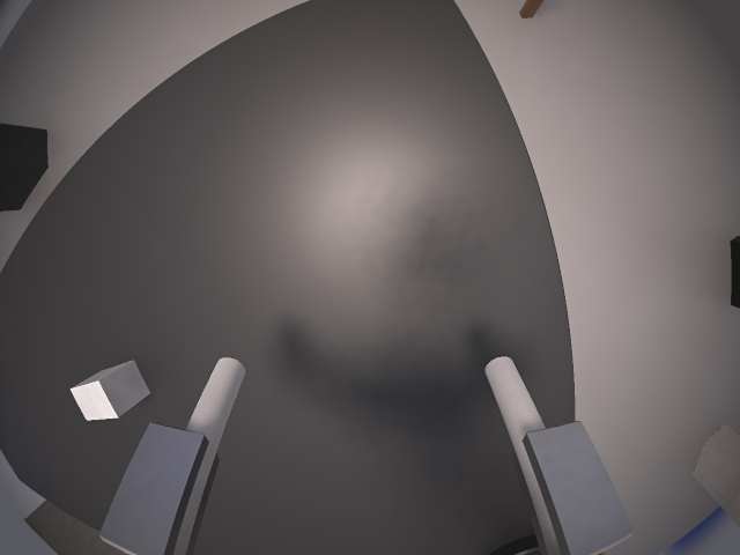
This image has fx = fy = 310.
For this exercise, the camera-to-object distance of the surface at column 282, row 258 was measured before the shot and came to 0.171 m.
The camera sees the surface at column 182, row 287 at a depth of 0.181 m.
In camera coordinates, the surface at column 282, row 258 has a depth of 0.171 m.
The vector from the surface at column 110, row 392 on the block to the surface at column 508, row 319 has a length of 0.284 m.
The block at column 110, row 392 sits 0.164 m from the camera.
